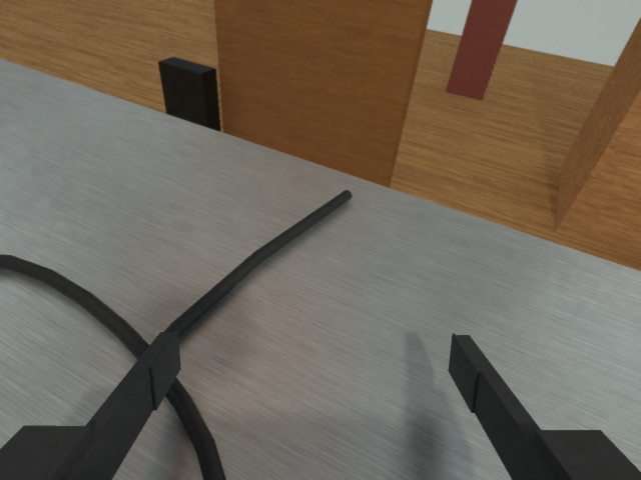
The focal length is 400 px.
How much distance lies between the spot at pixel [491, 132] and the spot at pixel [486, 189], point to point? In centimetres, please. around 62.3 cm
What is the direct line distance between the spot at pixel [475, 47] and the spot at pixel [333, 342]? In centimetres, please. around 264.9 cm
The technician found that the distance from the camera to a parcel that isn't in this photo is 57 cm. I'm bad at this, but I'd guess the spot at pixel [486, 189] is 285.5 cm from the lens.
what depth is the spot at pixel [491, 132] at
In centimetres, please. around 214.7 cm
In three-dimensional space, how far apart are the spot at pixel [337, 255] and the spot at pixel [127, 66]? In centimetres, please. around 272 cm
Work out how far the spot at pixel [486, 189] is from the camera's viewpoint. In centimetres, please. around 168.8 cm
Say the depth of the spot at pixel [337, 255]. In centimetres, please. around 21.1 cm
